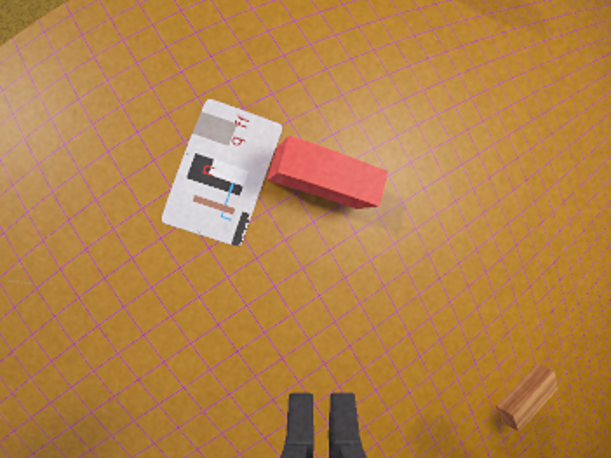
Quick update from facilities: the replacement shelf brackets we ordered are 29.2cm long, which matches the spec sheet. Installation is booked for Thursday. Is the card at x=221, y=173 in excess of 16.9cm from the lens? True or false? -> true
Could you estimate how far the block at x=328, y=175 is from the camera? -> approximately 22.4cm
